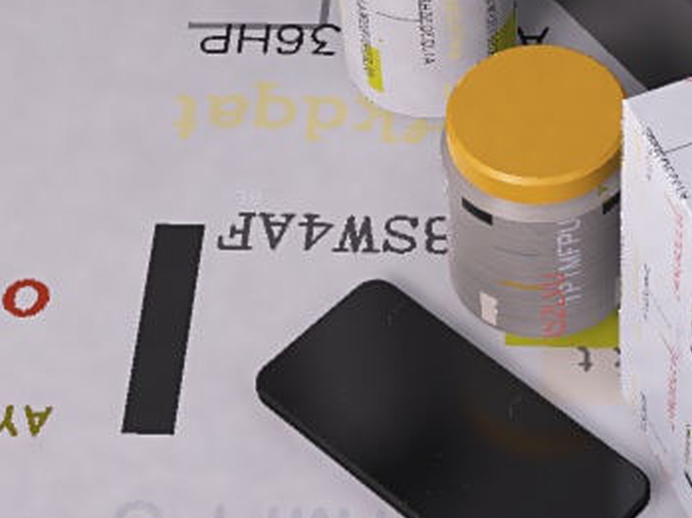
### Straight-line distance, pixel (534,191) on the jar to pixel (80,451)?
Roughly 20.8 centimeters.

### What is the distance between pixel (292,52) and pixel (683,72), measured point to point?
I'd say 17.4 centimeters.

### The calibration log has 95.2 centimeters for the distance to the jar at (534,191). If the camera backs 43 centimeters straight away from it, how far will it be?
That comes to 138.2 centimeters.

